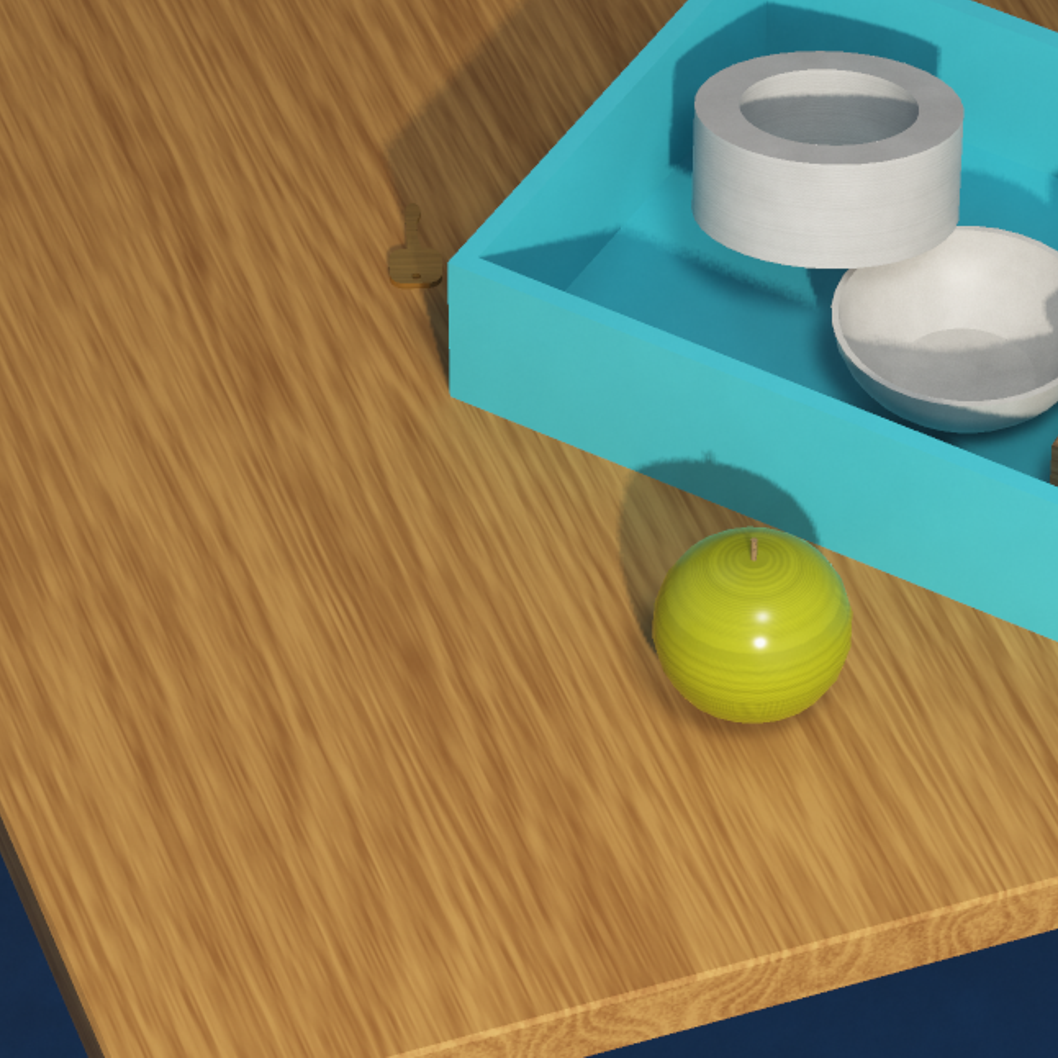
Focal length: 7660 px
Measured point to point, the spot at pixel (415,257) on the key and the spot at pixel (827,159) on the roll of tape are 20 centimetres apart.
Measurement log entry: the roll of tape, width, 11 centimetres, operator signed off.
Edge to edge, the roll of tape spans 11 centimetres.
